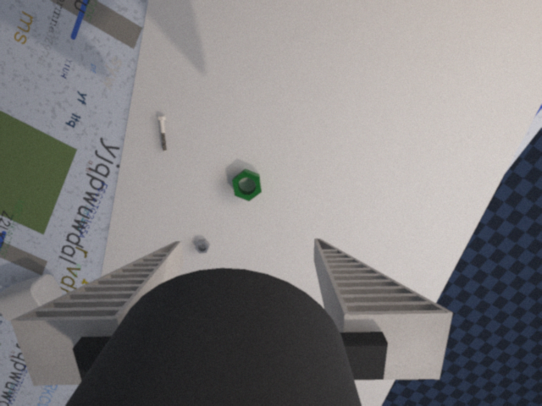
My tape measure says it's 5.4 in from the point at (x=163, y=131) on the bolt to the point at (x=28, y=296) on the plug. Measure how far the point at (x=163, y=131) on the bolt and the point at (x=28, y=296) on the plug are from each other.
5.4 in
